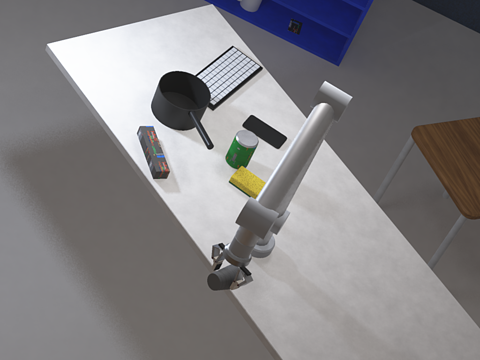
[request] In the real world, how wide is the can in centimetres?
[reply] 7 centimetres
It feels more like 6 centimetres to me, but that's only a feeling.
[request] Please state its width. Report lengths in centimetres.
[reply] 7 centimetres
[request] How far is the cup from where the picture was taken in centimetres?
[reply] 378 centimetres
